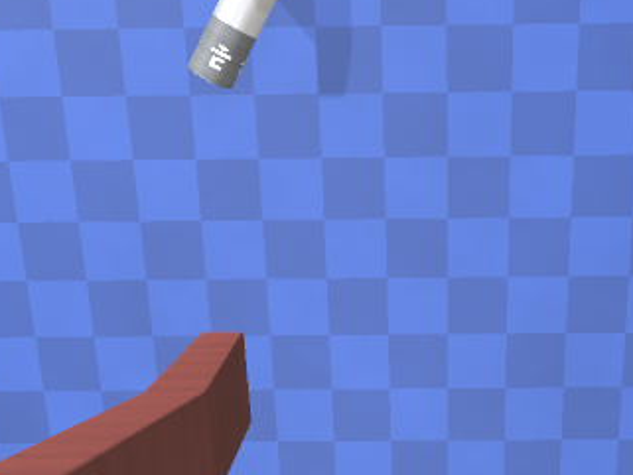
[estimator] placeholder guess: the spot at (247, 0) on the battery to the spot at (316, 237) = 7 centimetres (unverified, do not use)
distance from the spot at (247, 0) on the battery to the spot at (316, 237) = 8 centimetres.
